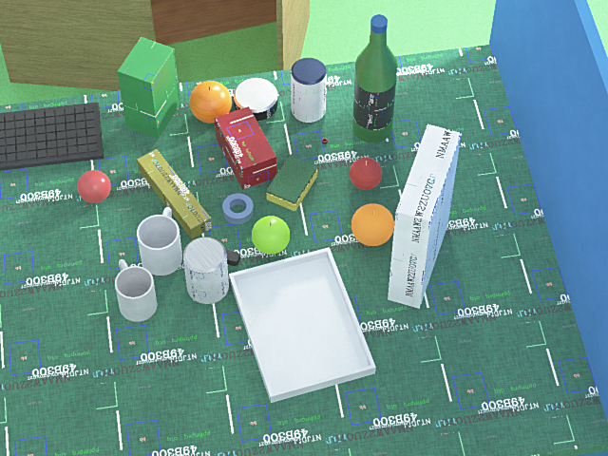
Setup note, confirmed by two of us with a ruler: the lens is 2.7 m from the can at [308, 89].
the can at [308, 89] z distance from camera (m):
2.7
